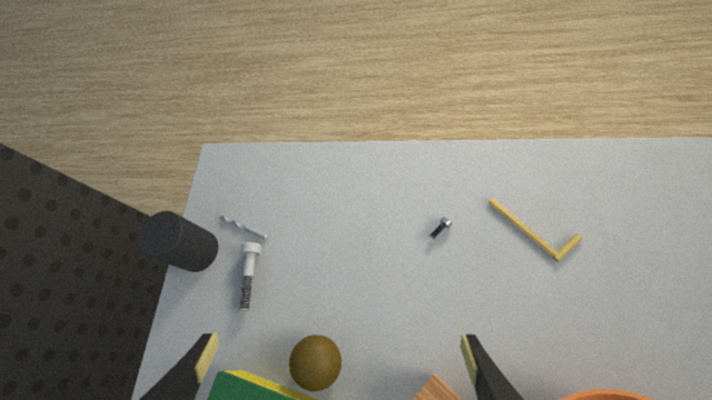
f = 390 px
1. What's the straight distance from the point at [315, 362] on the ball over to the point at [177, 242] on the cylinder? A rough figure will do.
About 0.16 m apart.
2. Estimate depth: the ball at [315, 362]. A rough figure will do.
Estimated at 0.3 m.
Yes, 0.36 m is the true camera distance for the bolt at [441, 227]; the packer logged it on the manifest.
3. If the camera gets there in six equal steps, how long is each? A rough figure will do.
It works out to 0.06 m.
